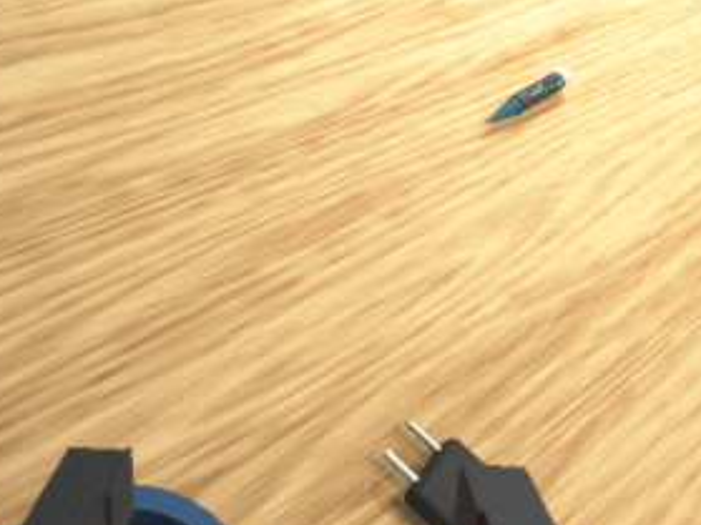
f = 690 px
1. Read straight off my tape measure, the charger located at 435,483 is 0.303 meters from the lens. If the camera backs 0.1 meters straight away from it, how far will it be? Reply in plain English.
Going by the figure you gave, it's 0.403 meters.
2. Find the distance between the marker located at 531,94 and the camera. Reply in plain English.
Depth: 0.463 meters.
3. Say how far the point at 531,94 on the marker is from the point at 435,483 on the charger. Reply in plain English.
I get 0.272 meters.
